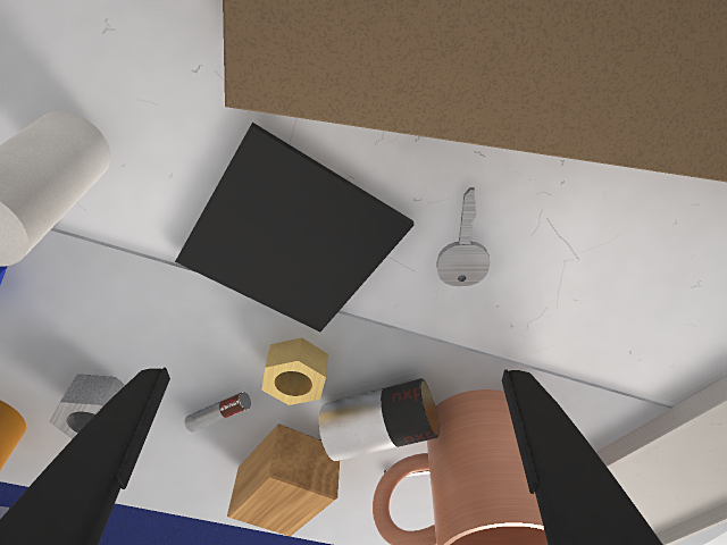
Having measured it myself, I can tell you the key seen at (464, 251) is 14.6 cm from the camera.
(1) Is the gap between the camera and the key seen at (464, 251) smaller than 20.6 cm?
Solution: yes
